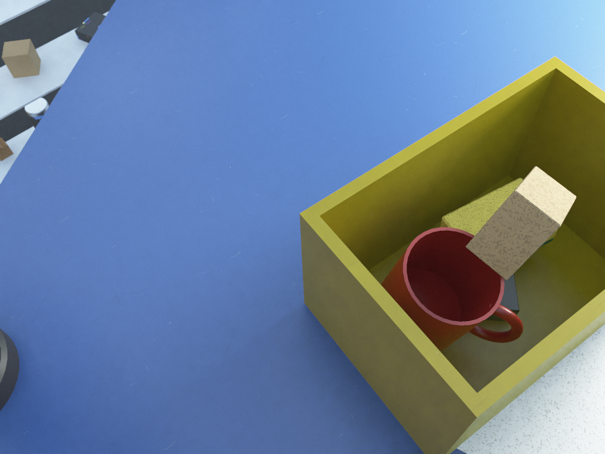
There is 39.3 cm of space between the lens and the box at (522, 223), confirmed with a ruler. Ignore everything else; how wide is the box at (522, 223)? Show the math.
Distance from the camera = 39.3 cm (as stated)
Opposite edges: (501, 204), (544, 242)
Size in the image = sqrt((544 - 501)^2 + (242 - 204)^2) = 57 px
Focal length: about 600 px
Actual size = distance from the camera * size in the image / focal length = 39.3 * 57 / 600 = 3.7 cm
